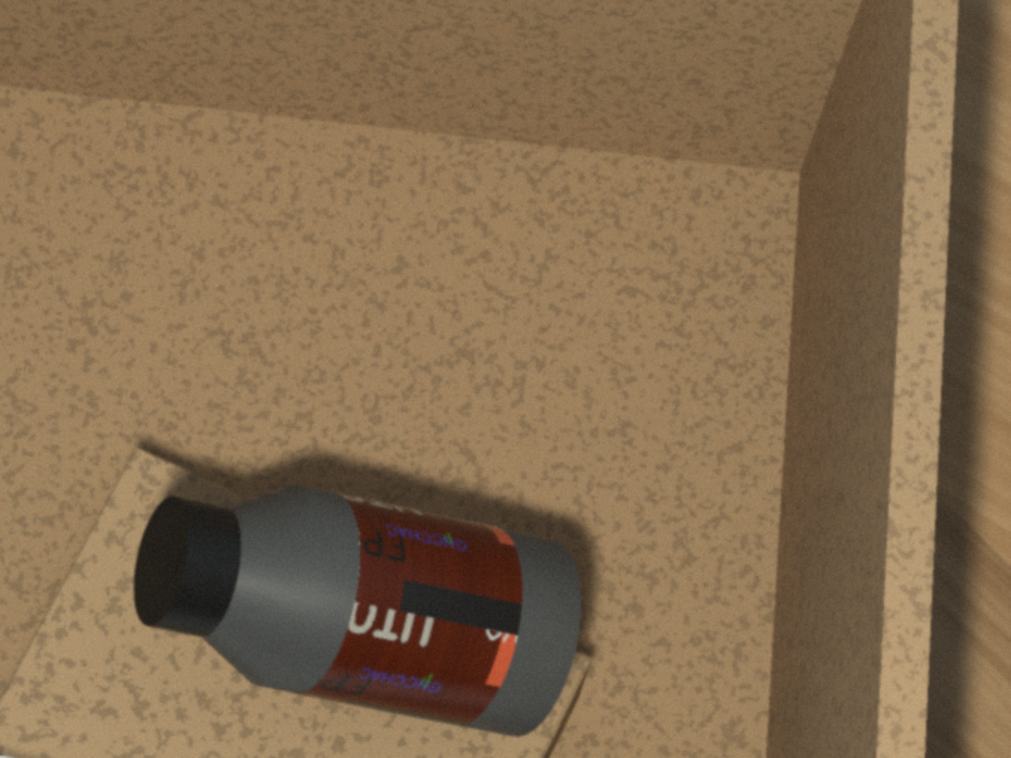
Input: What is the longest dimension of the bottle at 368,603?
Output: Estimated 0.102 m.
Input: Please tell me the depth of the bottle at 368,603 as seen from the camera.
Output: Looks like 1.122 m.
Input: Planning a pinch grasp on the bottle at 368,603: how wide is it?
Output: Looks like 0.046 m.
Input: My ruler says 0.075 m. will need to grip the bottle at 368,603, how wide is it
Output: 0.075 m wide.
